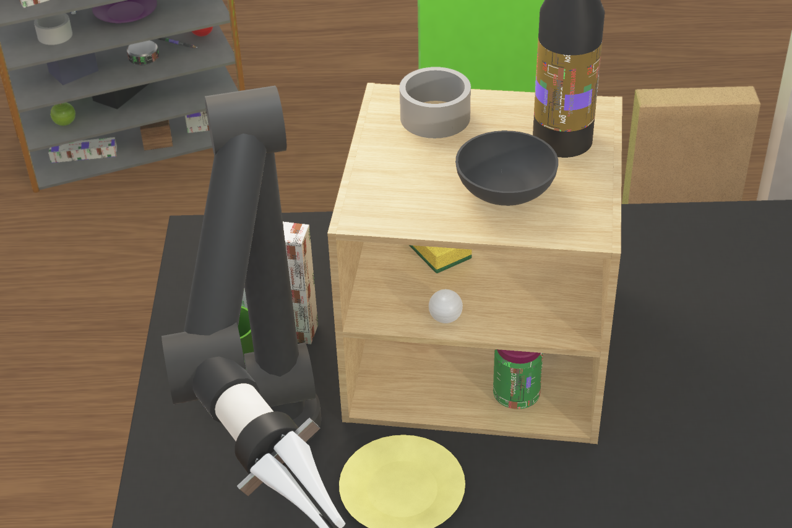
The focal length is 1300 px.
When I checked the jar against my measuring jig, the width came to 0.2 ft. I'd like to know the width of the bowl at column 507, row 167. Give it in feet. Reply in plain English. 0.4 ft wide.
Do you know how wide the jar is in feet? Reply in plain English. 0.2 ft wide.
